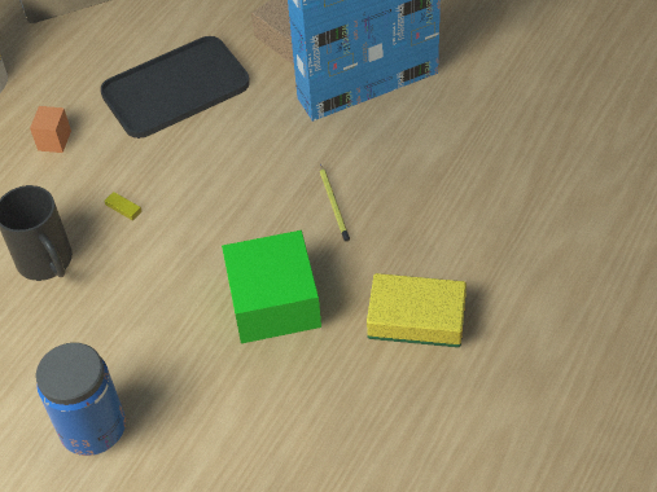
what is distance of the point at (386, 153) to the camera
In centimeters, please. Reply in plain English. Depth: 167 cm.
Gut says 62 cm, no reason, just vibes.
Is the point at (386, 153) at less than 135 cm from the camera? No.
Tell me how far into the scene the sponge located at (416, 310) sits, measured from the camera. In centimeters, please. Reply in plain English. I'd estimate 147 cm.
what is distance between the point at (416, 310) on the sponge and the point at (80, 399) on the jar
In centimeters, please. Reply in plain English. It comes to 41 cm.
